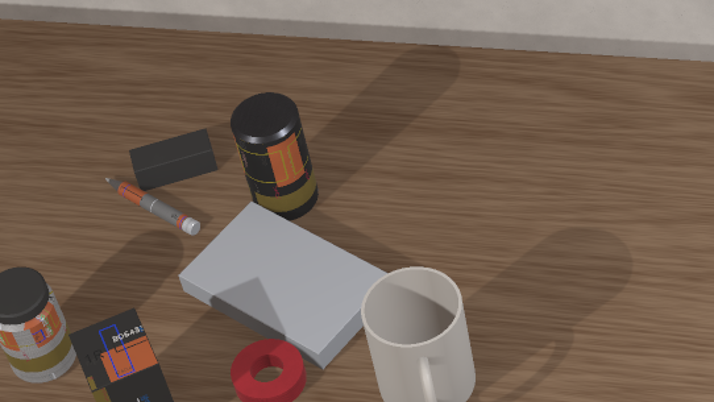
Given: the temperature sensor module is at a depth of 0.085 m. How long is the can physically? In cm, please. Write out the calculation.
Distance ≈ 198.9 cm
Endpoints: (257, 94), (291, 218)
Span in the image = sqrt((291 - 257)^2 + (218 - 94)^2) = 129 px
Focal length ≈ 2050 px
True span = distance * span in the image / focal length = 198.9 * 129 / 2050 = 12.5 cm
